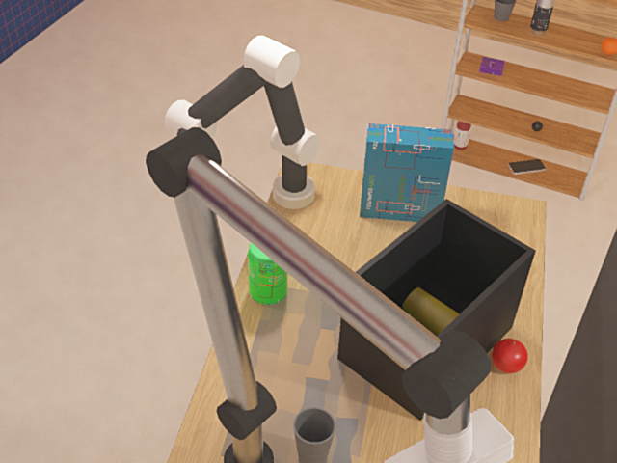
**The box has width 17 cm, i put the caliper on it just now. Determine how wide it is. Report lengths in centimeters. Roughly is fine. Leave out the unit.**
17

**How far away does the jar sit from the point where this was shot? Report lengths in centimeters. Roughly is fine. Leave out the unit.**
157

